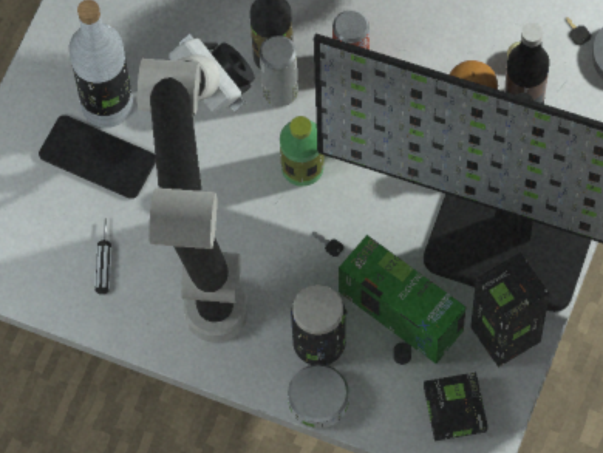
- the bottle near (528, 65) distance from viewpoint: 3.8 metres
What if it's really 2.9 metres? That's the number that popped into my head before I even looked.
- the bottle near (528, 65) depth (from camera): 3.8 metres
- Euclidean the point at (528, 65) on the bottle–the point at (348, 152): 0.3 metres
